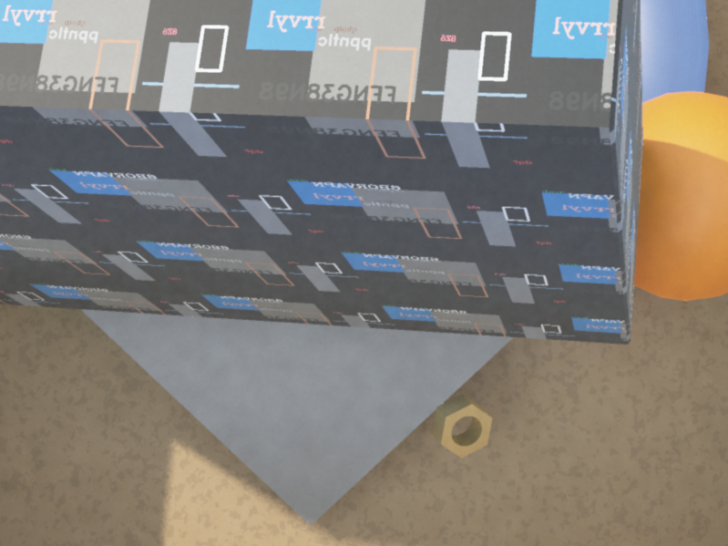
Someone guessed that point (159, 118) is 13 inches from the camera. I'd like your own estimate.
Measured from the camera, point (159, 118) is 10 inches away.
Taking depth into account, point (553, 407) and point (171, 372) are 5 inches apart.
